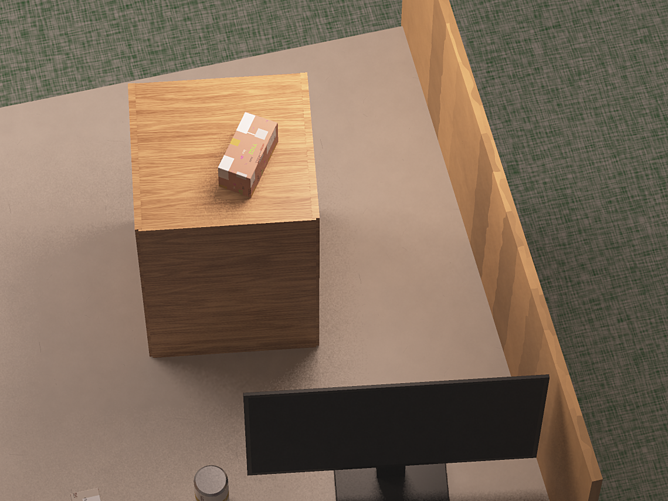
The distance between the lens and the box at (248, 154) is 507 cm.
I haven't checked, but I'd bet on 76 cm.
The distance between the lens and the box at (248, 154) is 507 cm.
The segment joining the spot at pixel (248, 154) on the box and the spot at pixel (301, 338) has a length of 56 cm.
